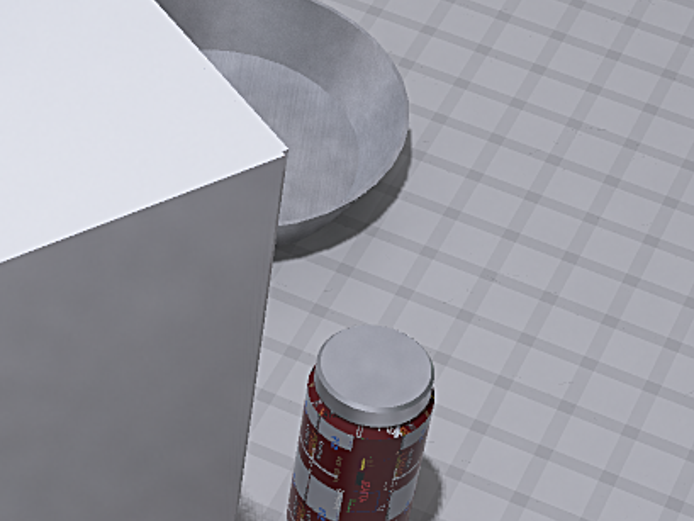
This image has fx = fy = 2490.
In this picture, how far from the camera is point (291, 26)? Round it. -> approx. 167 cm
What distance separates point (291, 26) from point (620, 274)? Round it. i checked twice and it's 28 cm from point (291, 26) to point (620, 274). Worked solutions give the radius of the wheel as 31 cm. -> 28 cm
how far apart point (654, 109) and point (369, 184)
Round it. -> approx. 25 cm
